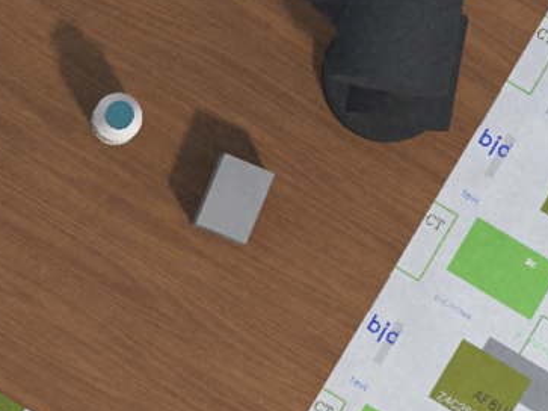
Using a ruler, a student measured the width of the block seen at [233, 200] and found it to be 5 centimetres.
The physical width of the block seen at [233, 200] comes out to 5 centimetres.
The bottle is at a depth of 287 centimetres.
